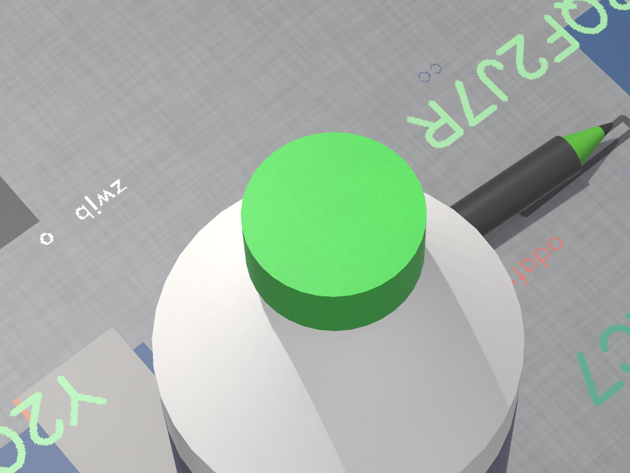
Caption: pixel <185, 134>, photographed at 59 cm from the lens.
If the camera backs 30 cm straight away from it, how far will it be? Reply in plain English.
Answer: That would be 89 cm.
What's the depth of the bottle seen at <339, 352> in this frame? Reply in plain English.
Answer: Seen from the camera, the bottle seen at <339, 352> lies at a depth of 38.9 cm.
